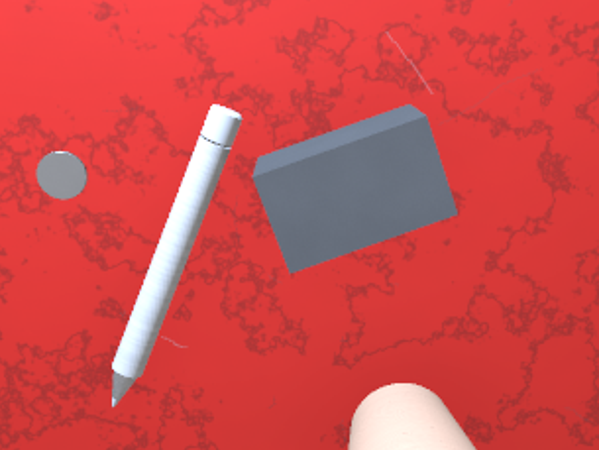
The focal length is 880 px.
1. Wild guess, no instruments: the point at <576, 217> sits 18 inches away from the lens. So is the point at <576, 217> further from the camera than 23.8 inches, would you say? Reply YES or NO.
NO
